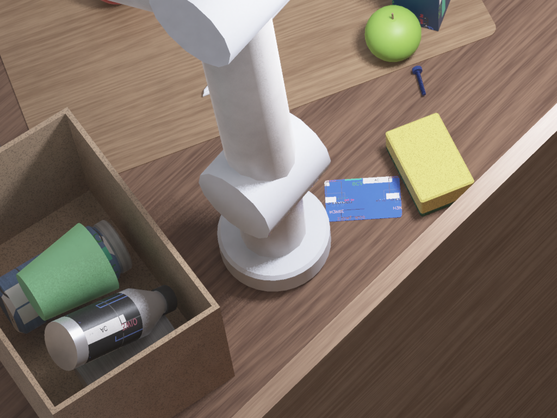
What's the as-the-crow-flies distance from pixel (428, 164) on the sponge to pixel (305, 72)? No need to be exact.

The distance is about 0.2m.

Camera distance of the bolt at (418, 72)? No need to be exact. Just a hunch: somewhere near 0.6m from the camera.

About 2.3m from the camera.

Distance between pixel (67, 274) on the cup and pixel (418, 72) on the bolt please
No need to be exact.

About 0.5m.

